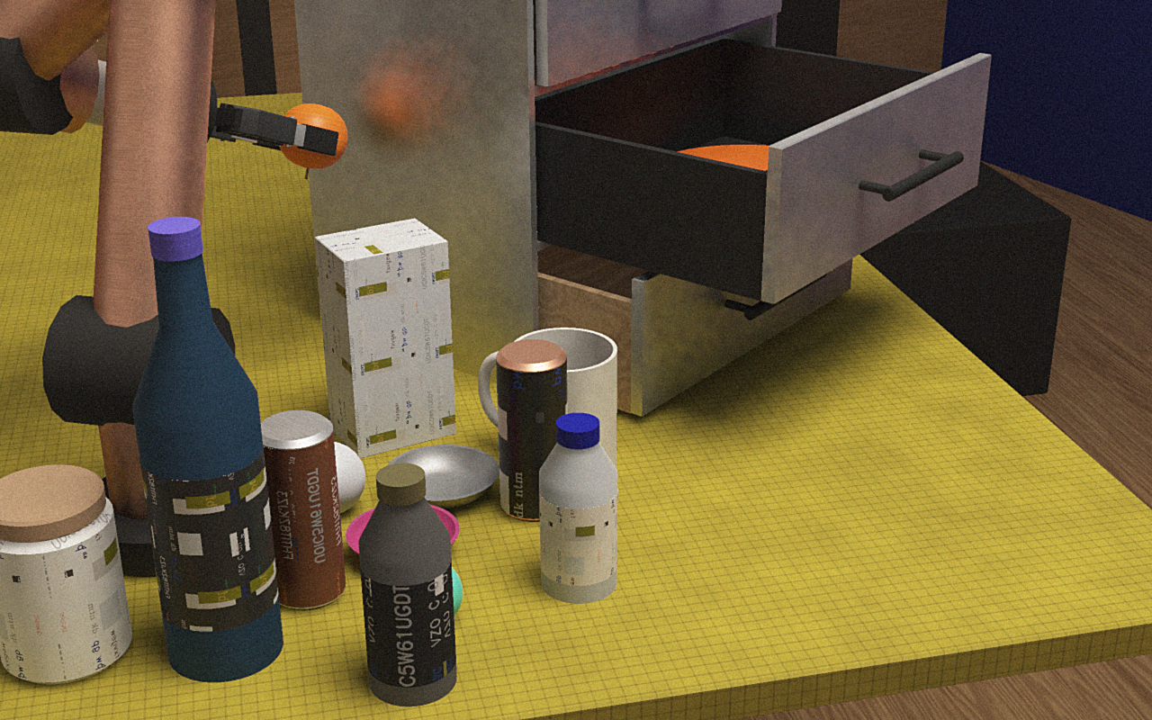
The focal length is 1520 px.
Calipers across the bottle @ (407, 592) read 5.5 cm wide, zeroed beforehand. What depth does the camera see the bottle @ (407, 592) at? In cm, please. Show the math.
Physical span = 5.5 cm (your figure)
Edges: (362, 587), (452, 582)
Span in the image = √((452 - 362)² + (587 - 582)²) = 90 px
Distance from the camera = focal length · physical span / span in the image = 1520 · 5.5 / 90 = 92.9 cm
